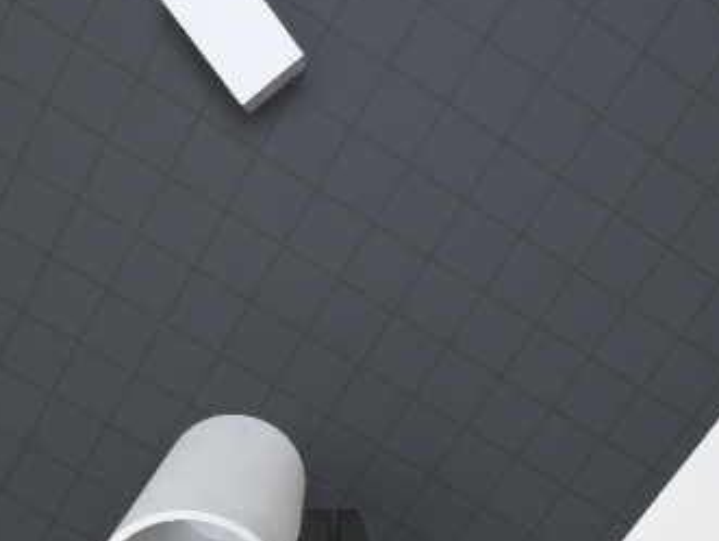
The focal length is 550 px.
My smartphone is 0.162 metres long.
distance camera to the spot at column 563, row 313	0.251 metres.
